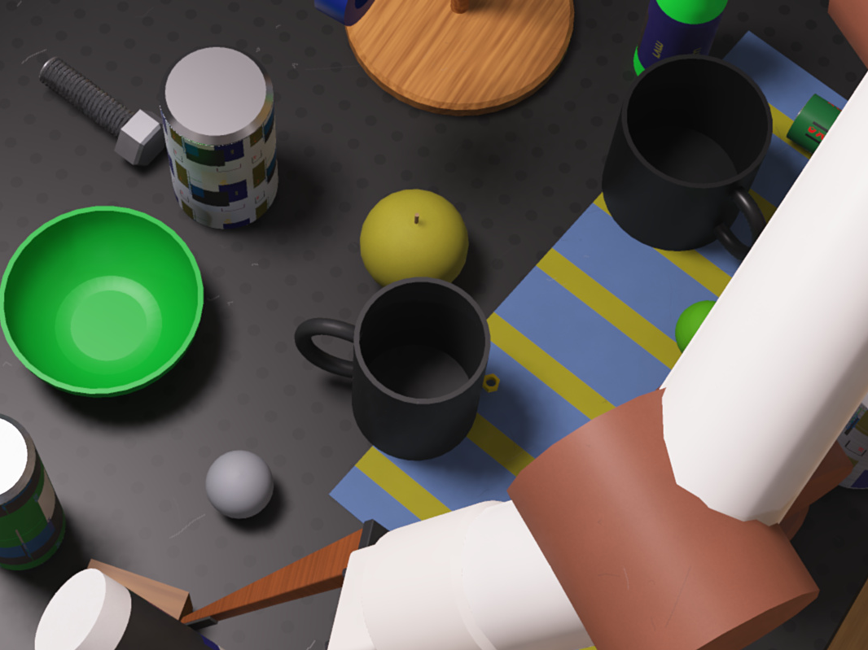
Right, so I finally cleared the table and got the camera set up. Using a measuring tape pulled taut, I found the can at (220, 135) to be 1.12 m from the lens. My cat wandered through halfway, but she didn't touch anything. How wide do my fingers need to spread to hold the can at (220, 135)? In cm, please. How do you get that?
Distance ~ 112.0 cm (your figure)
Edges: (166, 143), (274, 130)
Span in the image = sqrt((274 - 166)**2 + (143 - 130)**2) = 109 px
Focal length ~ 1920 px
Actual span = distance * span in the image / focal length = 112.0 * 109 / 1920 = 6.4 cm
